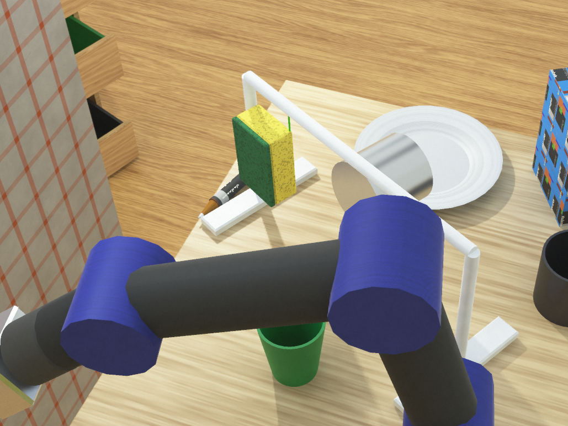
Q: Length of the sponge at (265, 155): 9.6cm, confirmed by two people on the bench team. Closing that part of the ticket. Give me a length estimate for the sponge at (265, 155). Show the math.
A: Physical span = 9.6 cm (from the question)
Answer: 9.6 cm
